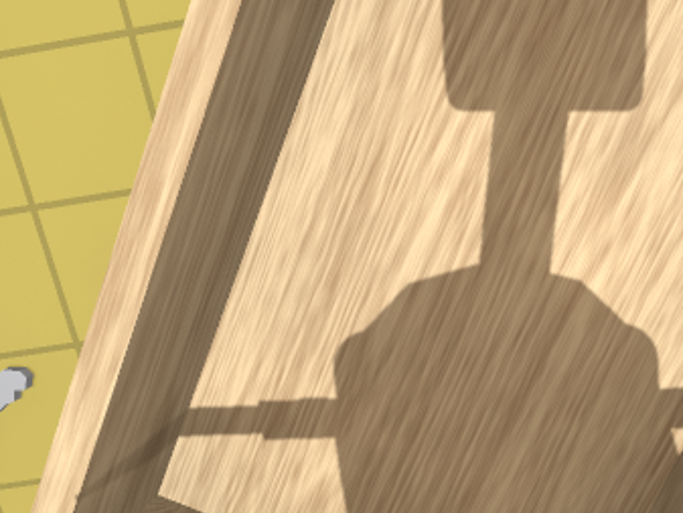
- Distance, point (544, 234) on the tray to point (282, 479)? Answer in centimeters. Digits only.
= 10
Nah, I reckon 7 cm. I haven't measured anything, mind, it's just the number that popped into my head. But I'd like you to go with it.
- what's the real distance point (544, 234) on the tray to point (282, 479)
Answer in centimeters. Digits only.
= 10
